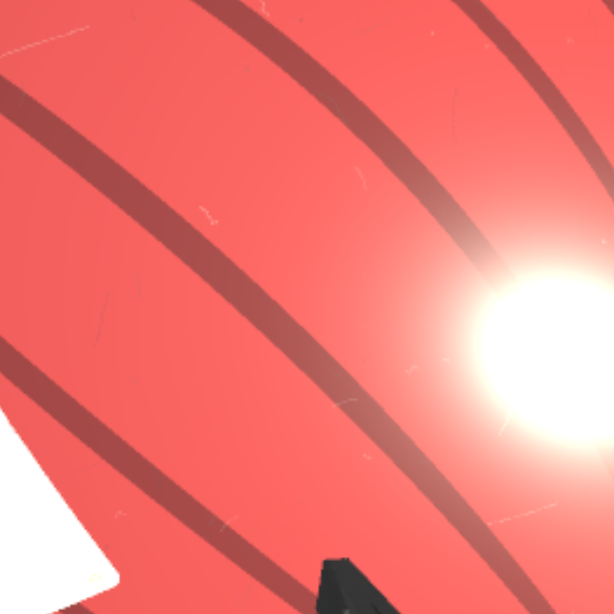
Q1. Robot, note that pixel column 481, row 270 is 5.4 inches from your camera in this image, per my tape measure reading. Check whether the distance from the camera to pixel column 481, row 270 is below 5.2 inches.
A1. Nope.

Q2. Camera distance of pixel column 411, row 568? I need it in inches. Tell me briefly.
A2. The z-distance from the camera to pixel column 411, row 568 is 5.7 inches.

